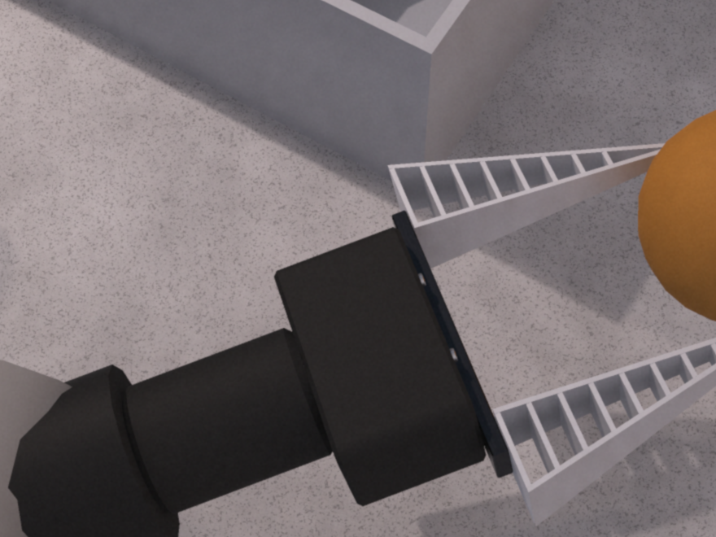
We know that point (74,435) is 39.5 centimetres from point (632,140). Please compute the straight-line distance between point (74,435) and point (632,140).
39.5 centimetres
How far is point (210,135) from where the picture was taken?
77.4 centimetres
